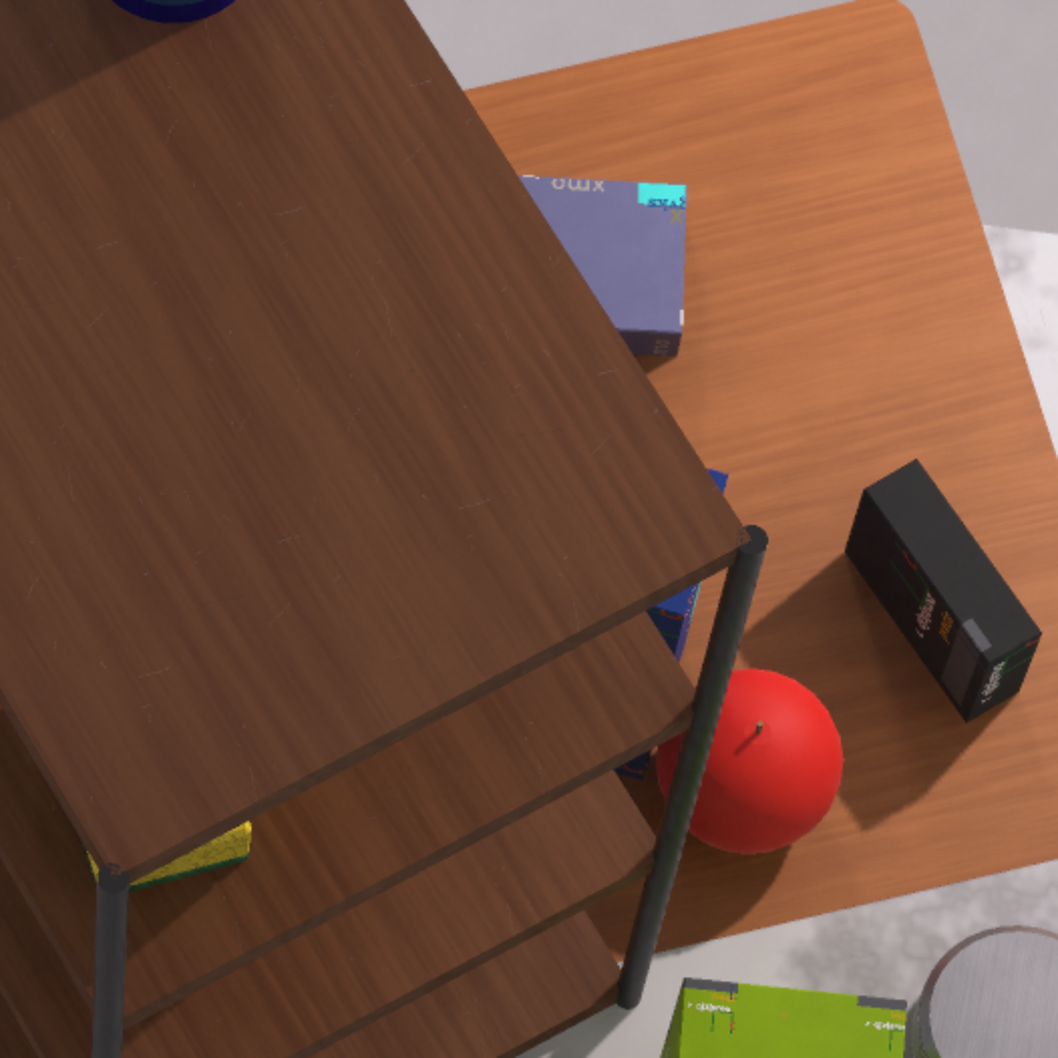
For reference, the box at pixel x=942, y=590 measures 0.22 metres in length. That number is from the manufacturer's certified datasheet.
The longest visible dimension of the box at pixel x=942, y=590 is 0.22 metres.
